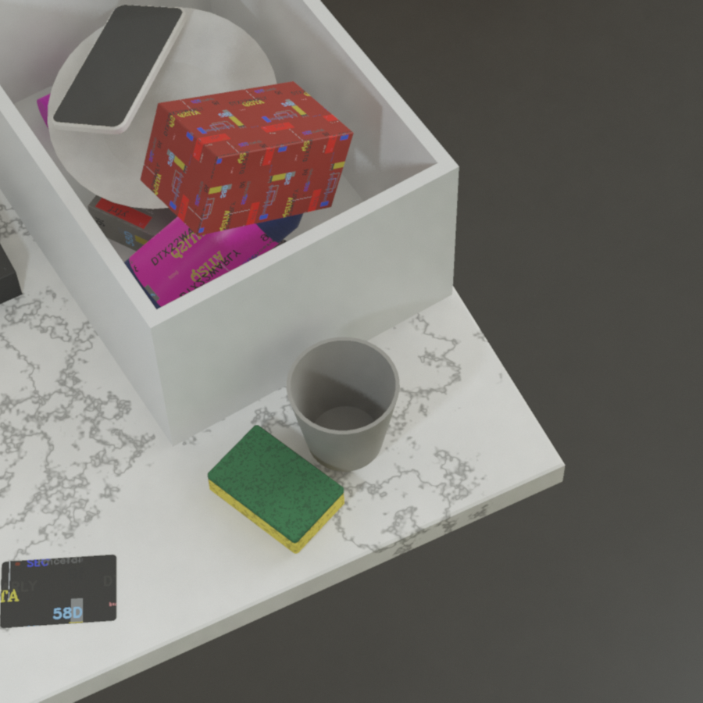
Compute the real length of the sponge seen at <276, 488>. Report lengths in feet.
0.3 ft
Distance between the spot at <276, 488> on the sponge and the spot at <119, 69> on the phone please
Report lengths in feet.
1.2 ft
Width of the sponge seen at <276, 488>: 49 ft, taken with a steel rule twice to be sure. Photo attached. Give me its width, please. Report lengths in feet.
Roughly 0.2 ft. The 49 ft figure must have the wrong number or unit.
